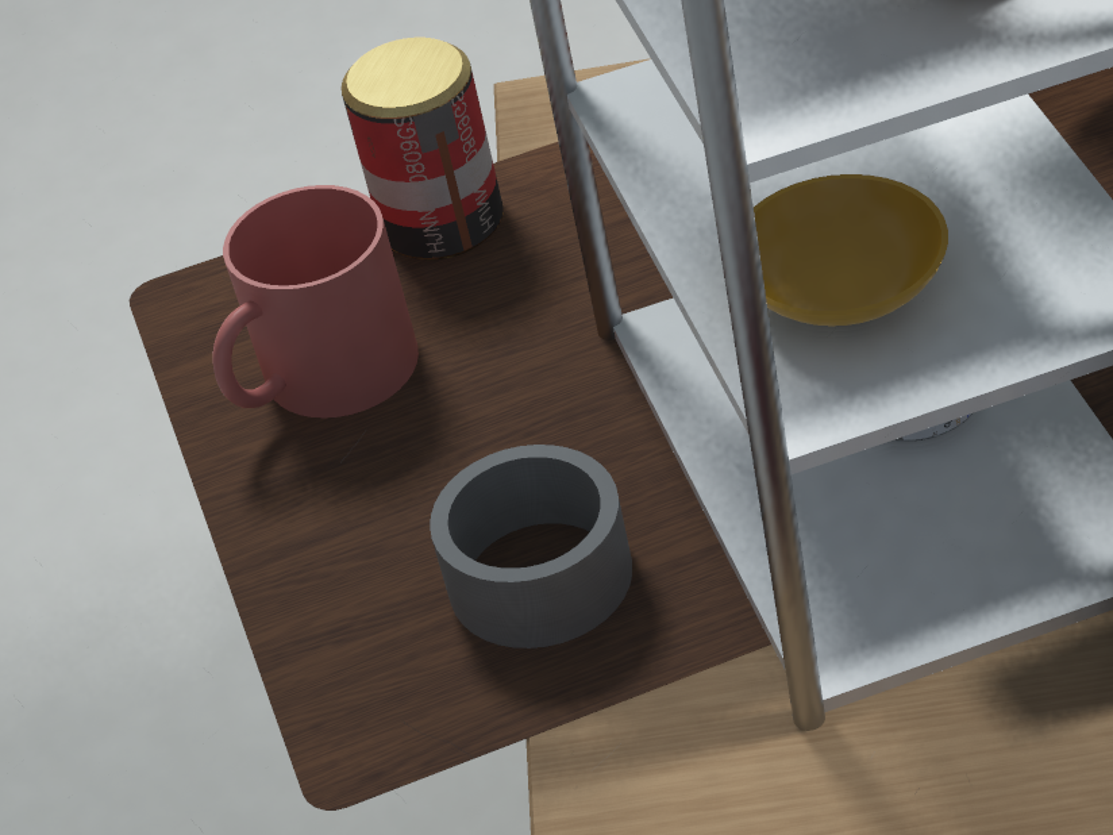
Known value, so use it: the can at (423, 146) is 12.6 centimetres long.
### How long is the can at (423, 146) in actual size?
Along its longest axis, the can at (423, 146) measures 12.6 centimetres.

